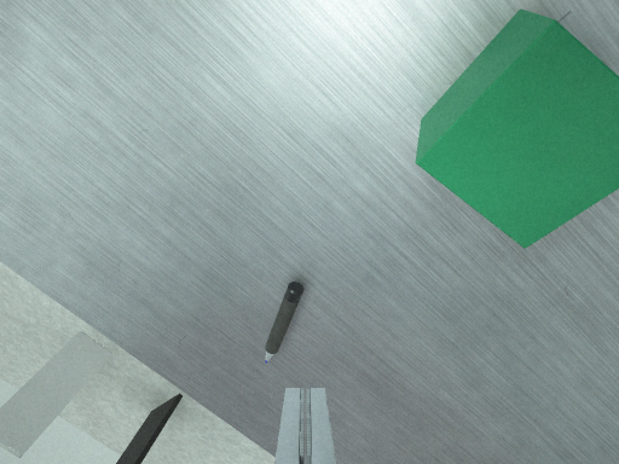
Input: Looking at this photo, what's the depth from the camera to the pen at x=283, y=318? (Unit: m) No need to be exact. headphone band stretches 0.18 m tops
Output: 0.23 m
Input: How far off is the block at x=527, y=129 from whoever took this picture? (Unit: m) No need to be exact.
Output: 0.1 m
